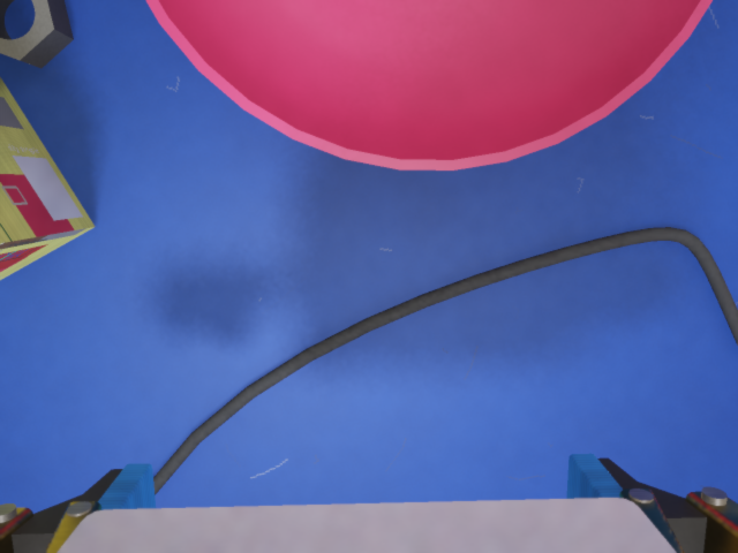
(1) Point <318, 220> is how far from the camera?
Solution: approximately 20.8 cm
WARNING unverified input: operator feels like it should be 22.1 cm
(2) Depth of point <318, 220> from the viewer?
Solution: approximately 20.8 cm
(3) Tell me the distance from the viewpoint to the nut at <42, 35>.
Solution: approximately 18.1 cm
